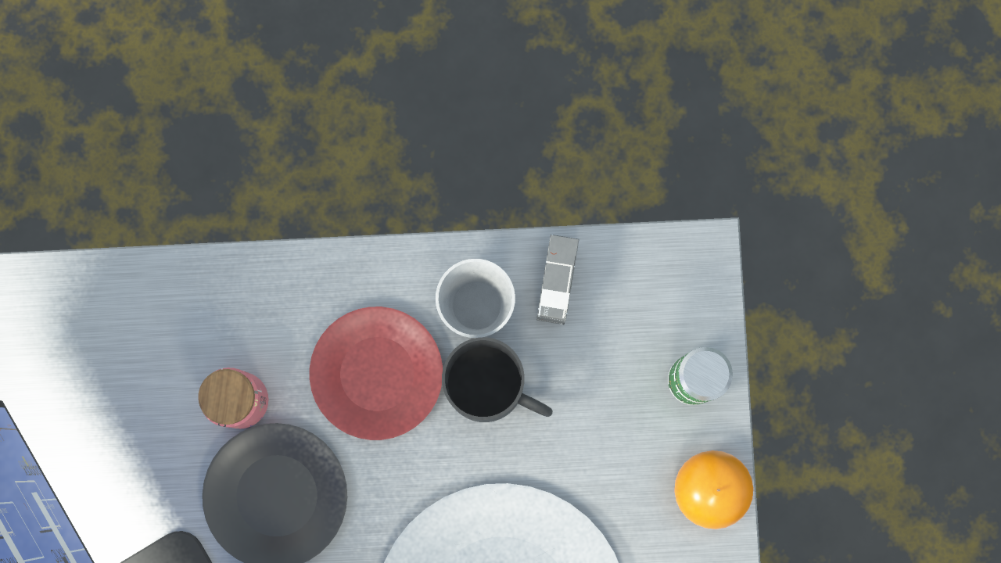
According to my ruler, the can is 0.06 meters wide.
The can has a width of 0.06 meters.
